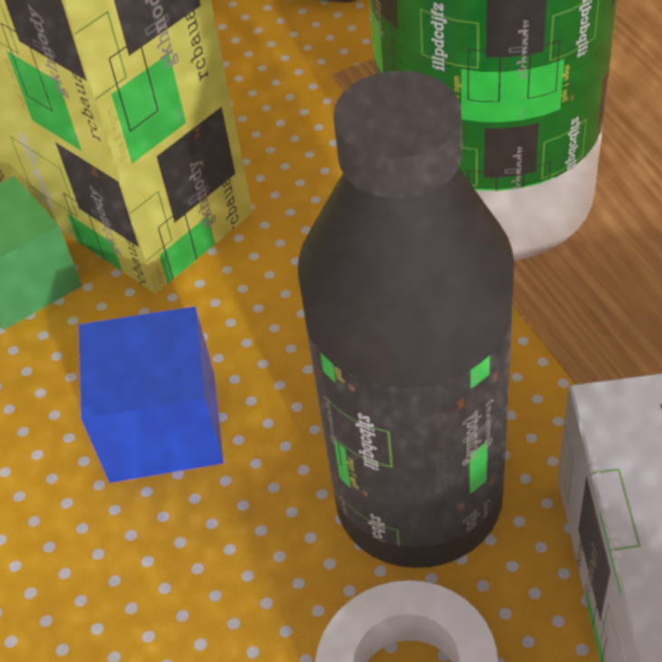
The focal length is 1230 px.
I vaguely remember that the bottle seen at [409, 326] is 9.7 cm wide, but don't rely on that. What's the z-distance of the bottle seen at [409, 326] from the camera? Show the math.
True span ~ 5.5 cm
Endpoints: (305, 319), (511, 319)
Span in pixels = 511 - 305 = 206 px
Distance = focal length * true span / span in pixels = 1230 * 5.5 / 206 = 32.8 cm
